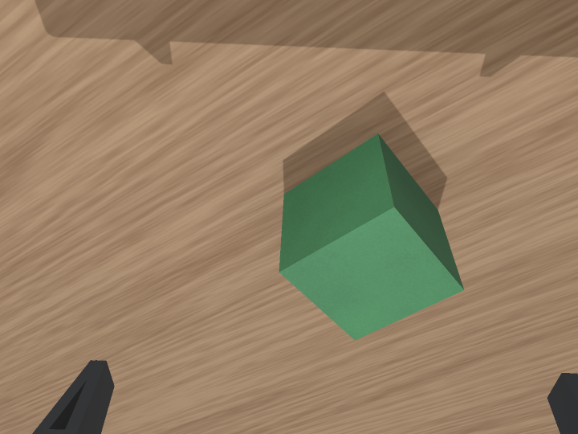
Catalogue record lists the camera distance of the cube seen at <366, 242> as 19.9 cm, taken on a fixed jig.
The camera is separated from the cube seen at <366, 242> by 19.9 cm.
